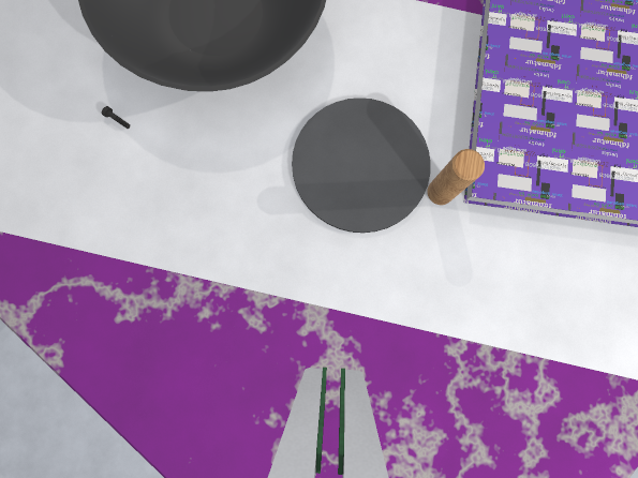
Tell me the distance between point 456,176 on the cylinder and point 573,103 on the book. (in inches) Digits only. 5.1
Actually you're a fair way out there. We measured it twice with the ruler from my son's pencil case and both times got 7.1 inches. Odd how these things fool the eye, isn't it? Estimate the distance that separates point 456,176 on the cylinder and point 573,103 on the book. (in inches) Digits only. 7.1
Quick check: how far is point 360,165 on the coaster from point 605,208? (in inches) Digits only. 9.4
